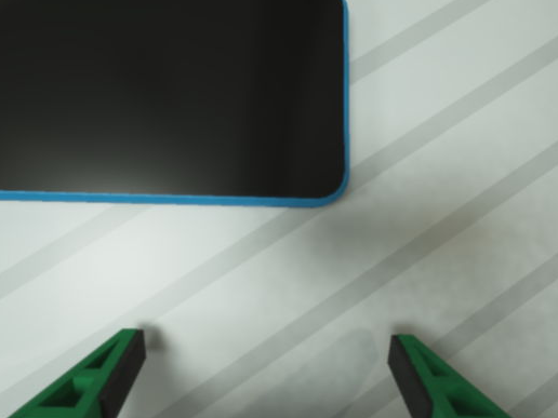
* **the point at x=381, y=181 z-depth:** 12cm.
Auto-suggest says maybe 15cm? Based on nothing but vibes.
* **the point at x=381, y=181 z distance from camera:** 12cm.
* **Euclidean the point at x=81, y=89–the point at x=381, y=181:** 9cm.
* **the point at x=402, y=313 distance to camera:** 11cm.
